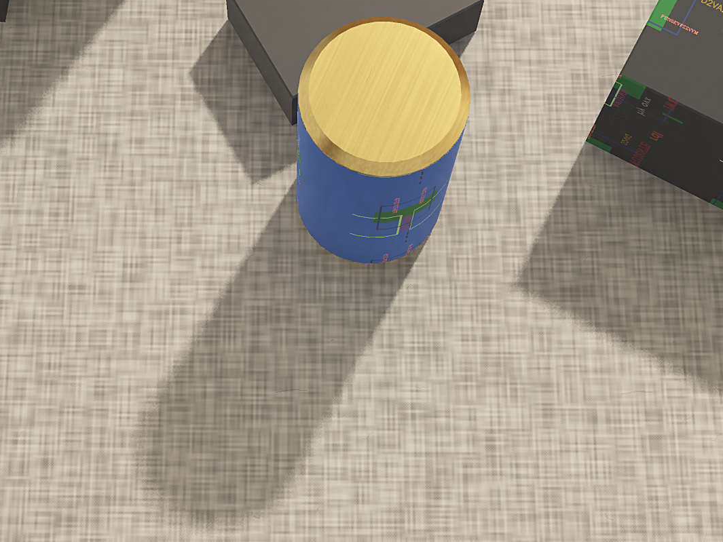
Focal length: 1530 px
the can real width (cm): 6.4
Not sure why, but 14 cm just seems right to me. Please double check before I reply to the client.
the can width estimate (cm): 6.4
